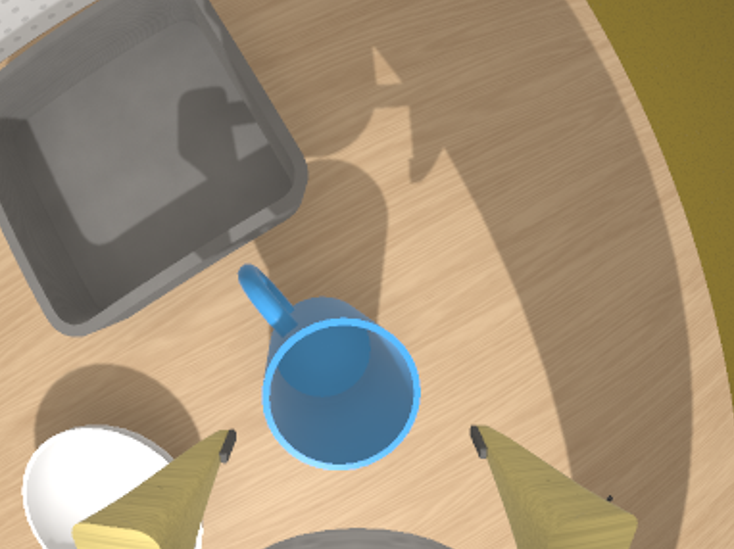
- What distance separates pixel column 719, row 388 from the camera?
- 14.6 in
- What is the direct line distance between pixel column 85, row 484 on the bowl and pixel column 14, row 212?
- 7.5 in
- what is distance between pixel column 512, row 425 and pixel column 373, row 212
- 7.1 in
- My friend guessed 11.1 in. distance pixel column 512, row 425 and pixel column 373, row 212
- 7.1 in
